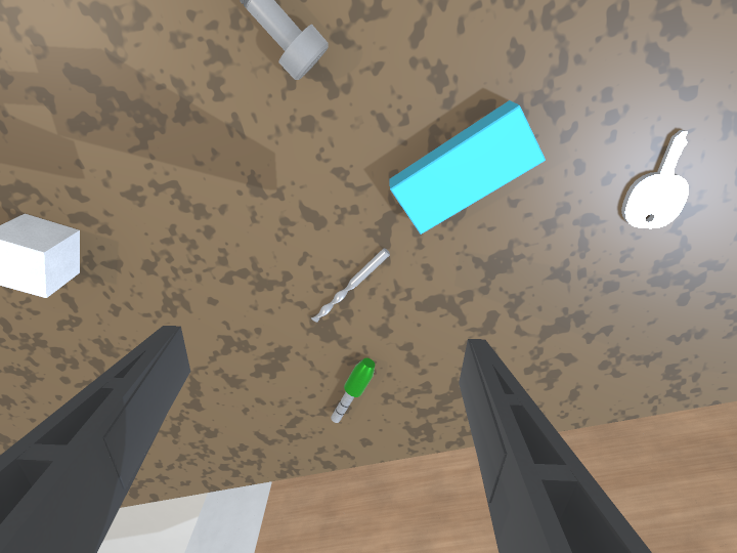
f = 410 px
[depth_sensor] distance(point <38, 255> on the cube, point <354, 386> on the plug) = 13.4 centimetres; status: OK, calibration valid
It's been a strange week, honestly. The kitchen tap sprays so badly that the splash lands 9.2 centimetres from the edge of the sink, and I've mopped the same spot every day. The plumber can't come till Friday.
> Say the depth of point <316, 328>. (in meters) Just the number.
0.188
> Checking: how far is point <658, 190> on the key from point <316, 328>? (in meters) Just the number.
0.144
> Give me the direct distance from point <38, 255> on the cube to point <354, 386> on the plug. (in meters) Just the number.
0.134
